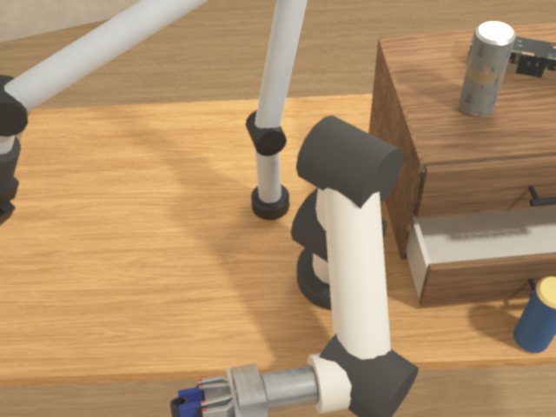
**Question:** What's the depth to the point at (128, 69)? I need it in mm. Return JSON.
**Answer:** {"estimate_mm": 2975}

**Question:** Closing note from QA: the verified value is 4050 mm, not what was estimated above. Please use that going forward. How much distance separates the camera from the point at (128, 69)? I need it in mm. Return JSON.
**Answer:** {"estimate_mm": 4050}

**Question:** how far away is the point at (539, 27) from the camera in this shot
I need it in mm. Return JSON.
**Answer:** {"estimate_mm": 1455}

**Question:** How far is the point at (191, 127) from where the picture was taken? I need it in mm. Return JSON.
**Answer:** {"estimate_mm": 1741}

